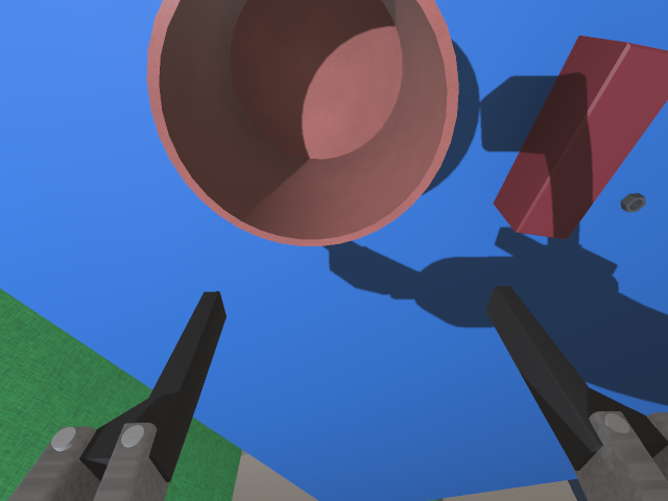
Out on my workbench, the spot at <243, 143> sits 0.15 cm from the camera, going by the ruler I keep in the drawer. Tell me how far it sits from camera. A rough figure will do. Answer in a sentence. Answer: It looks closer to 0.15 m, so I'd double-check that 0.15 cm.
